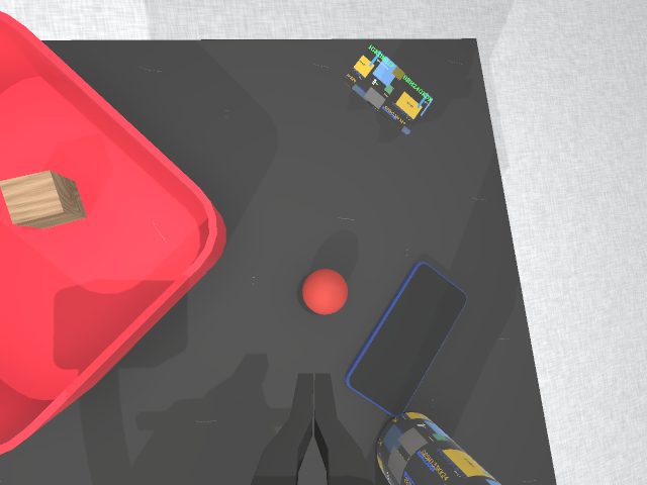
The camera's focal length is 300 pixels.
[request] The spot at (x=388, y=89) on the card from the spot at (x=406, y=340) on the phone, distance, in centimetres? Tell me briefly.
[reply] It's about 25.5 centimeters.
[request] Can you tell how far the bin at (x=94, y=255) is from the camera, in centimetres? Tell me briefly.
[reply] I'd estimate 24.4 centimeters.
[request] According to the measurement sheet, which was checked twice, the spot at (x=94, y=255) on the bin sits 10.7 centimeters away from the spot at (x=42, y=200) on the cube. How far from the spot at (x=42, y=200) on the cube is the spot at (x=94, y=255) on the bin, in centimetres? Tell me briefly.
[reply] It comes to 10.7 centimeters.
